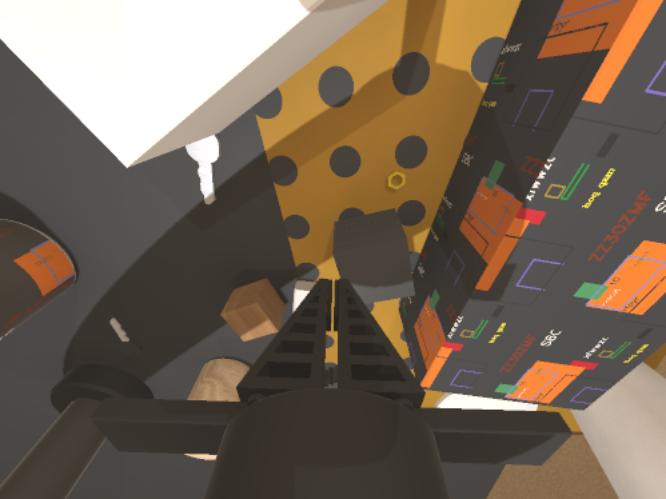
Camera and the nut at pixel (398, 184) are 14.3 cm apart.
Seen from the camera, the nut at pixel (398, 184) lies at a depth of 14.3 cm.
